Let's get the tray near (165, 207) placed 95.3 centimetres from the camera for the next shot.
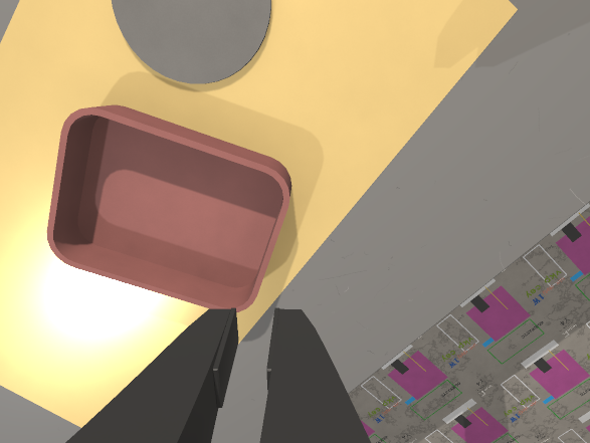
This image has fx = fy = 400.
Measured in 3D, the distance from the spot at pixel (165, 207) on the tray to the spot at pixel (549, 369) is 142 centimetres.
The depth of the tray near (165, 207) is 29.7 centimetres.
